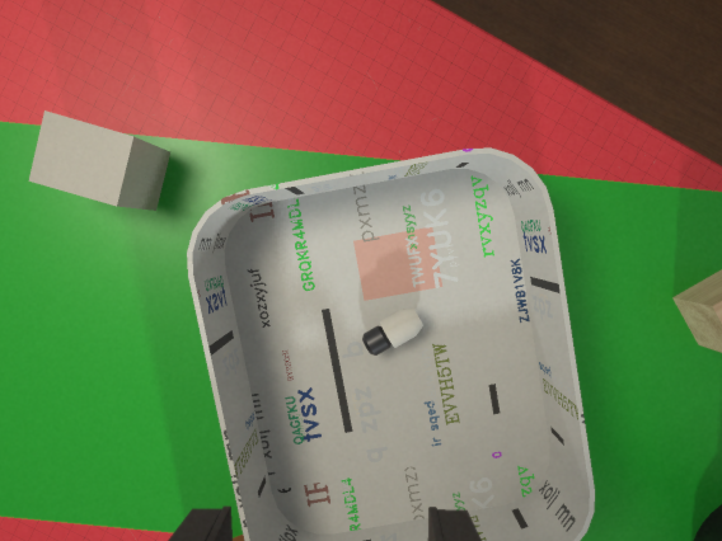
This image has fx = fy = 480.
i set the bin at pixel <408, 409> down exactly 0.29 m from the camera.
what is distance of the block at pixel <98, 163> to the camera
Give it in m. 0.24
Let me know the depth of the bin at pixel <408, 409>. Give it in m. 0.29
